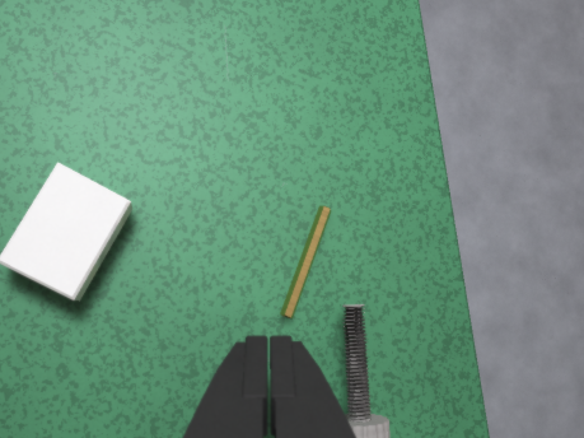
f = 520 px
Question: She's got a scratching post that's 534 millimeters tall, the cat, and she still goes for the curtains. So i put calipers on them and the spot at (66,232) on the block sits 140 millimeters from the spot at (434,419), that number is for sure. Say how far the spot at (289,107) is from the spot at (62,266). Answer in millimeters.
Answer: about 95 millimeters

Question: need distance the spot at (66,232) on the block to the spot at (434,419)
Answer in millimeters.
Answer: 140 millimeters

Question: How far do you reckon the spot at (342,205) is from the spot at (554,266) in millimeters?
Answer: about 964 millimeters

